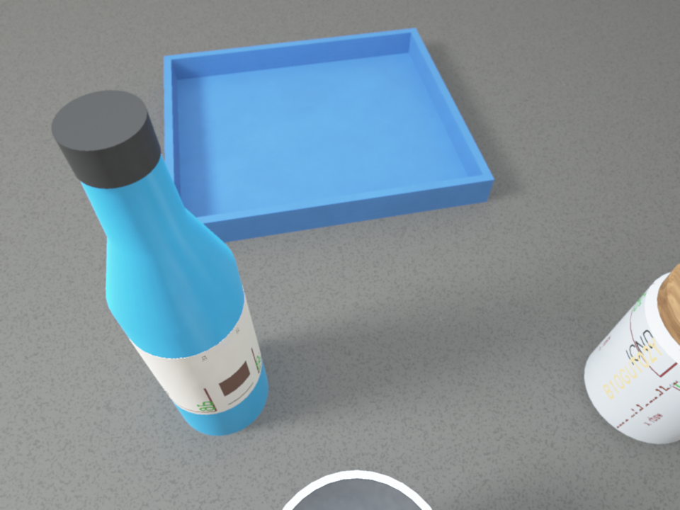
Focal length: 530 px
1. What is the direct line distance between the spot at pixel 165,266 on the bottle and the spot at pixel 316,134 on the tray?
32.2 cm
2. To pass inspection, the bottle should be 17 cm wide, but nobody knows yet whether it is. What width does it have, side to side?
5.3 cm
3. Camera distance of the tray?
50.6 cm
